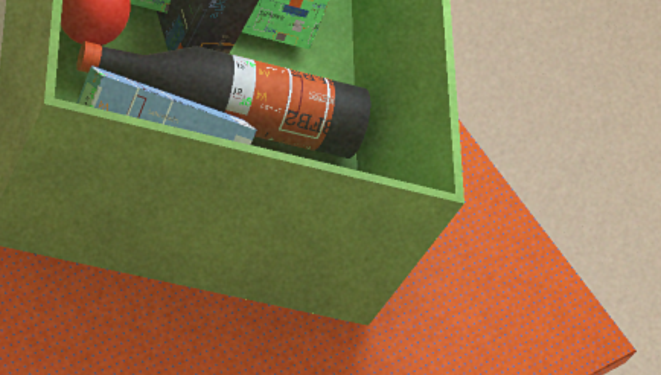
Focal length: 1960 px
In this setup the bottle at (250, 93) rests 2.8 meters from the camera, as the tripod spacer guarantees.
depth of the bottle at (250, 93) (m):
2.8
